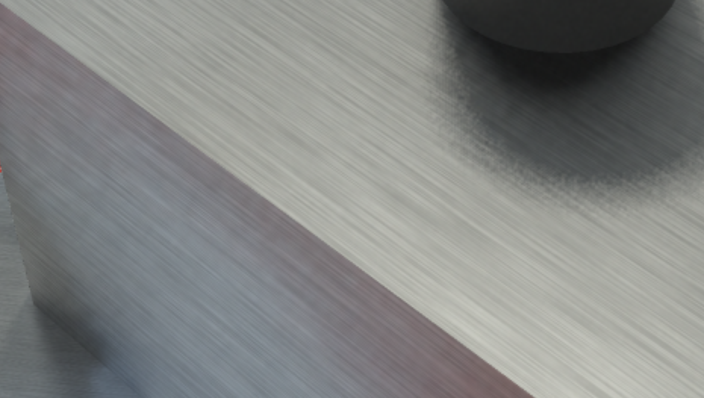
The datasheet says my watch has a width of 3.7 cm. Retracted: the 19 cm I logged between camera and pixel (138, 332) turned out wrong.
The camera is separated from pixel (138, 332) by 73.2 cm.
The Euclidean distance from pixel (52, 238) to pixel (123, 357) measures 5.9 cm.
